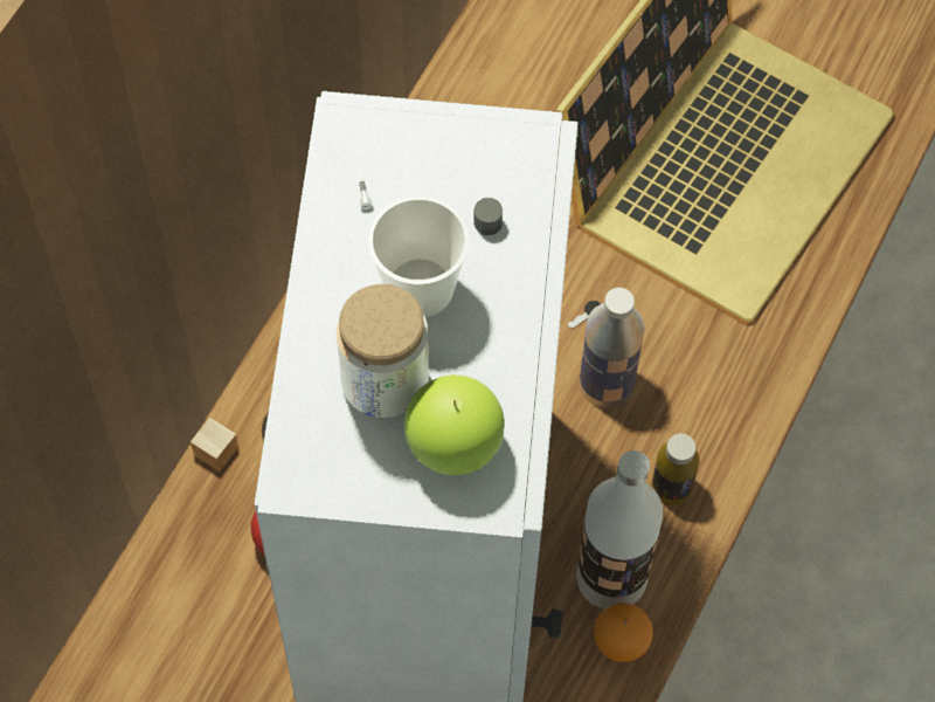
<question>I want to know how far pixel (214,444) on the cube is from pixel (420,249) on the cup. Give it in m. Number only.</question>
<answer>0.62</answer>
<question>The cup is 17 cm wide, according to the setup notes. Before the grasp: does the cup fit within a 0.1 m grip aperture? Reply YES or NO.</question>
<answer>NO</answer>
